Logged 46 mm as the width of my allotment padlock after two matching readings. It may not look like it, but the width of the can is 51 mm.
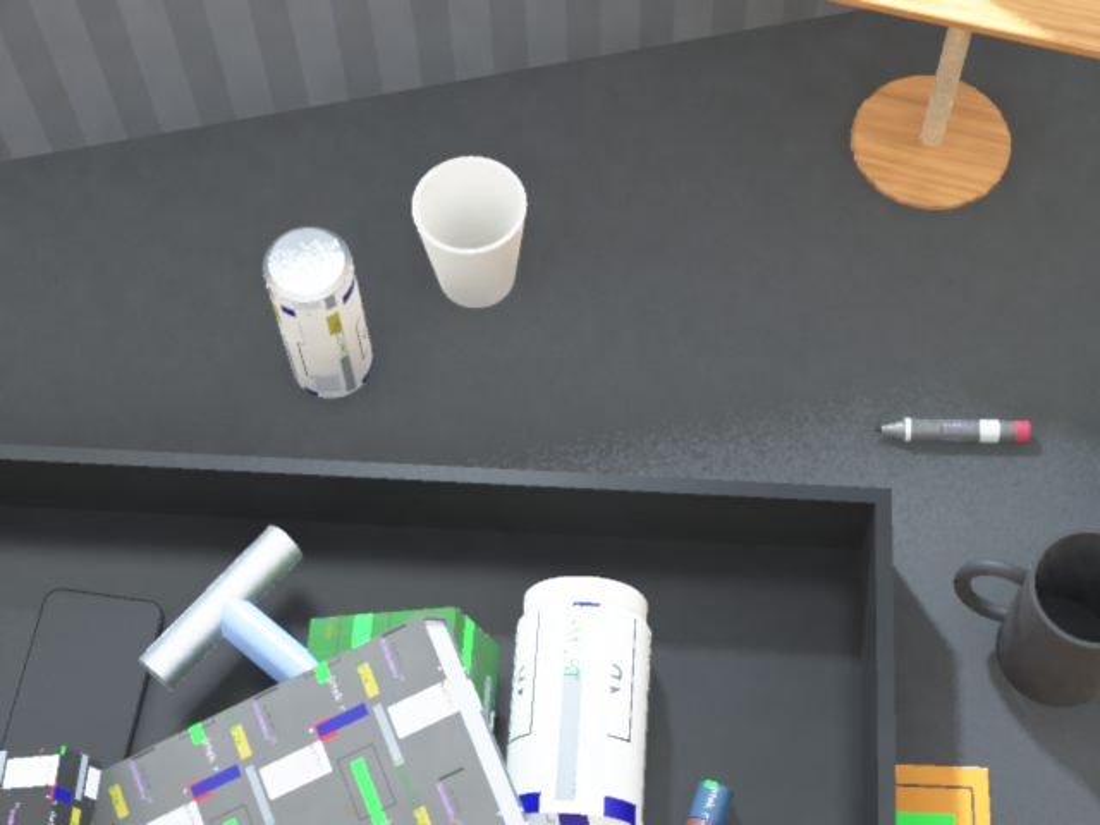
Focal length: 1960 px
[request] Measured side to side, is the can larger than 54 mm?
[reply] no
